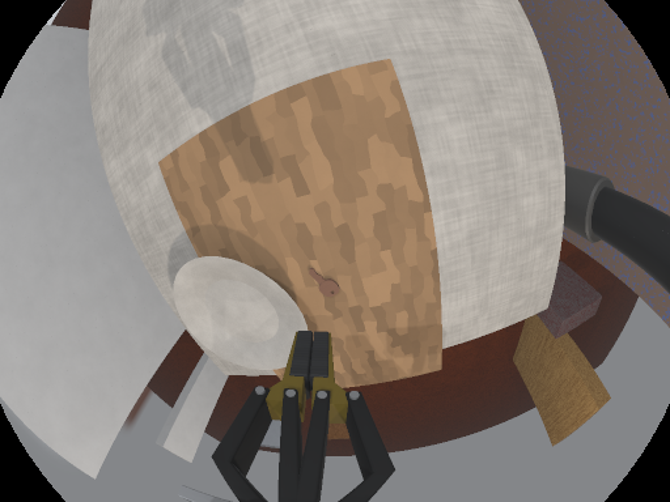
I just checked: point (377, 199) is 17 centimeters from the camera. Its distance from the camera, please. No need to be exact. 17 centimeters
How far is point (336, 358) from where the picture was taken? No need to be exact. about 25 centimeters
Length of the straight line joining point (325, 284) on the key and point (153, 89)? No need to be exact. about 26 centimeters
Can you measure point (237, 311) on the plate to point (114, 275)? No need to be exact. about 37 centimeters
